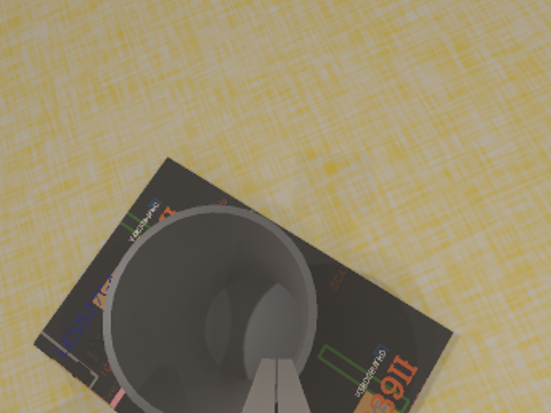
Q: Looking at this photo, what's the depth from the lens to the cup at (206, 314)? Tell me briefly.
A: I'd estimate 29.1 centimeters.
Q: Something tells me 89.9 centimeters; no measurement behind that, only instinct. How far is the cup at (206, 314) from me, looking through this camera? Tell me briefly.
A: Maybe 29.1 centimeters.
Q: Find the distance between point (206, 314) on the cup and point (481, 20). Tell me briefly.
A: Around 23 centimeters.
